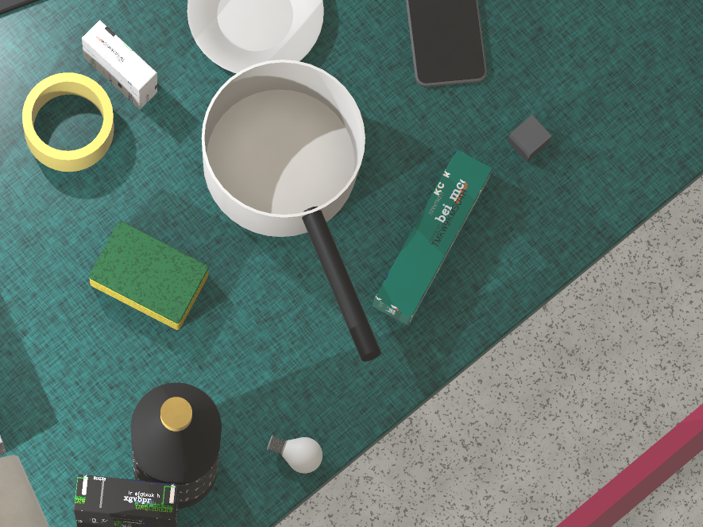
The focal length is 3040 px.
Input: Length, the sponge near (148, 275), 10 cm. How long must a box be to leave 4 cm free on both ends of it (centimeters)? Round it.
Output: 18
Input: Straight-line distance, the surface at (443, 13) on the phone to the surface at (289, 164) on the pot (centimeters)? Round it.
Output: 22
